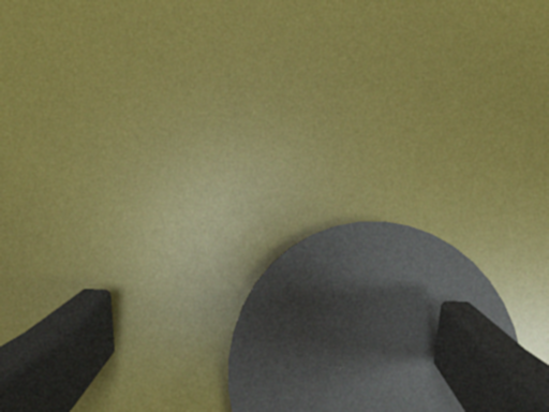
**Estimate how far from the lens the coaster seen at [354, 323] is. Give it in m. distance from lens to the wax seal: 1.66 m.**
0.12

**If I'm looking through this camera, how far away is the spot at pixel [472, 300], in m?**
0.12

